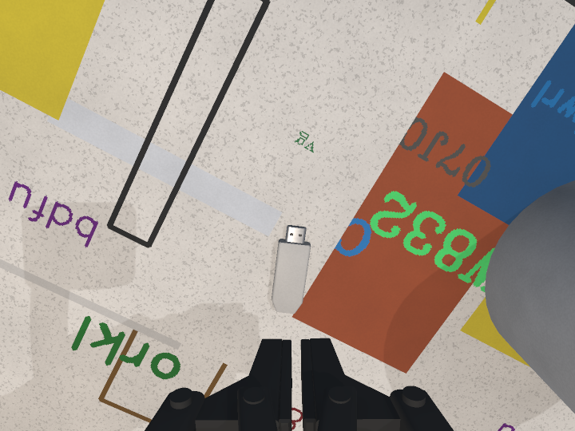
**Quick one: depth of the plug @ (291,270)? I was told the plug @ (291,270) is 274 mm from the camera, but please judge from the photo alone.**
Close to 165 mm.

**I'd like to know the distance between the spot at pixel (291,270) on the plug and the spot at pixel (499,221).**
Approximately 92 mm.

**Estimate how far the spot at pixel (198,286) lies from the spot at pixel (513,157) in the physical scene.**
About 144 mm.

